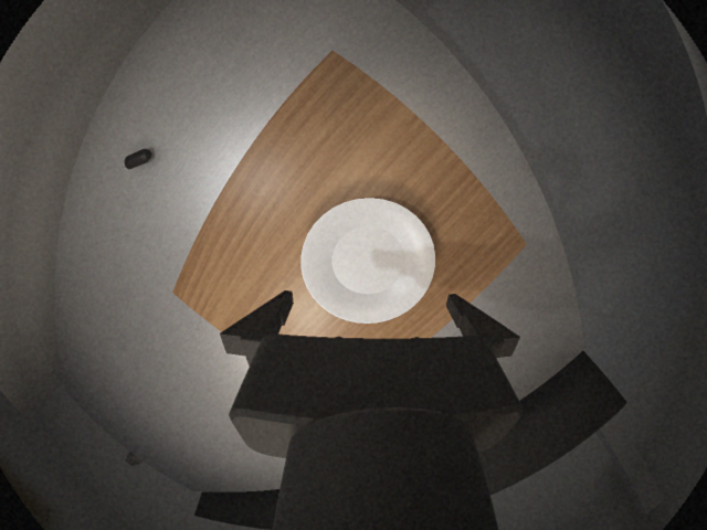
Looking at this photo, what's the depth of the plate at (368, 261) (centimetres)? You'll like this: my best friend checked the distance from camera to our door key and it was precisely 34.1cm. roughly 27.7cm
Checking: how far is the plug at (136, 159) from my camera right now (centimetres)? roughly 21.2cm
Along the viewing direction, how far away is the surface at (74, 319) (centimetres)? roughly 34.7cm
